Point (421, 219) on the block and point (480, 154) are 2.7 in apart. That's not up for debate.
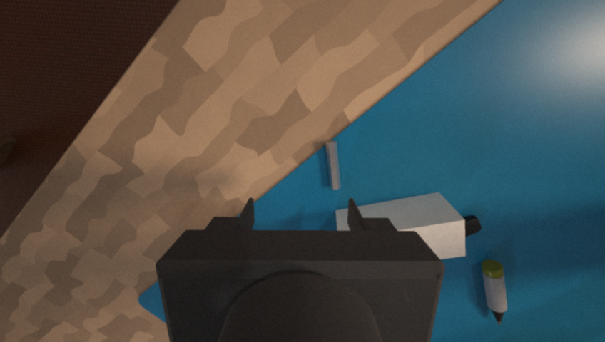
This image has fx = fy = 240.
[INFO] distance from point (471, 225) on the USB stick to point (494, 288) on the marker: 2.6 in.
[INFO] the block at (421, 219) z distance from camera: 6.7 in.
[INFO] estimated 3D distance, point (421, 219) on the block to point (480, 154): 2.7 in.
